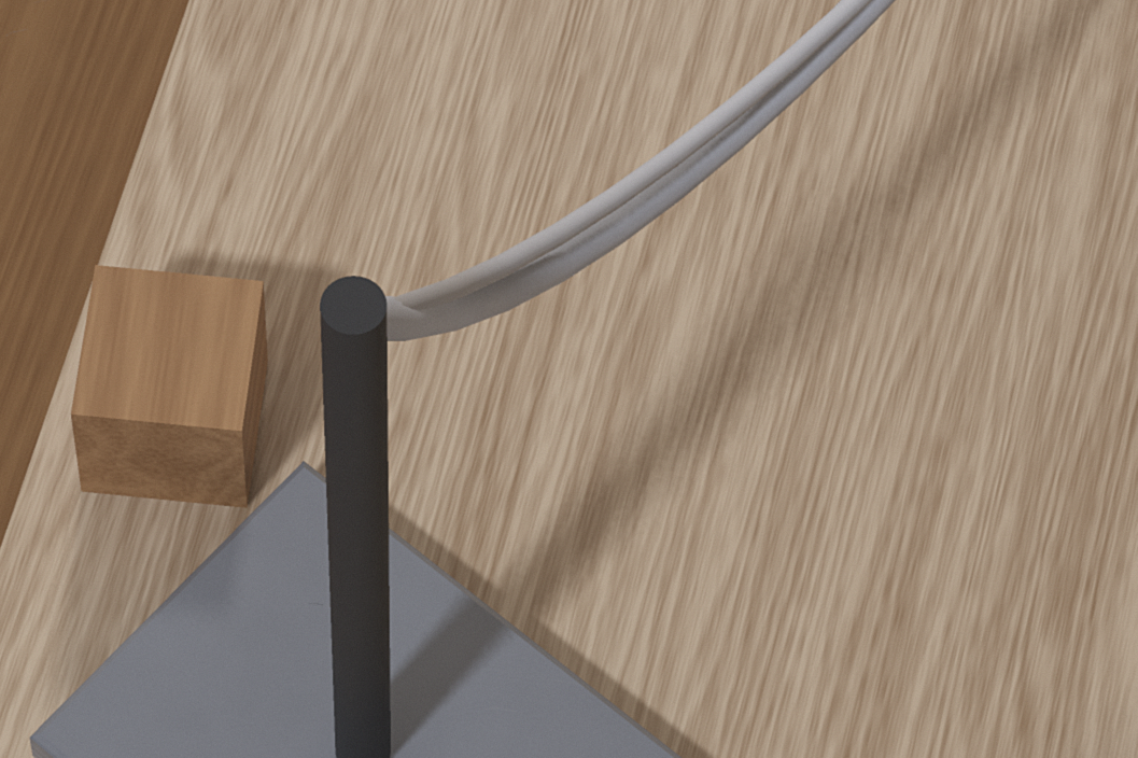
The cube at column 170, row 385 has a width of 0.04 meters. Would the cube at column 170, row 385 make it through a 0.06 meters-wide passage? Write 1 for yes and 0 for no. 1
